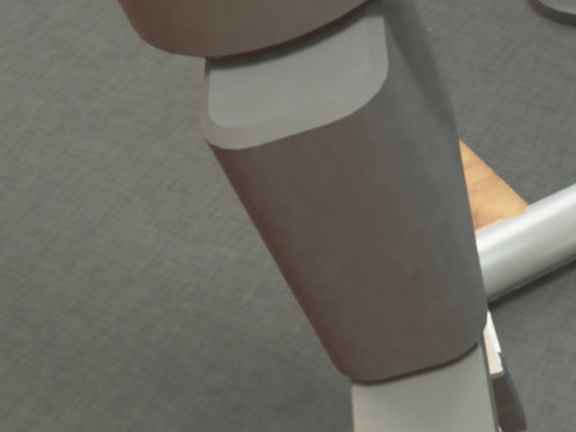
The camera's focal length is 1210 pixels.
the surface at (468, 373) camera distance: 19.9 centimetres
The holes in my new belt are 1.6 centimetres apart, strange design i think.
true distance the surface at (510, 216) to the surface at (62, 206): 18.4 centimetres
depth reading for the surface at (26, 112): 54.7 centimetres
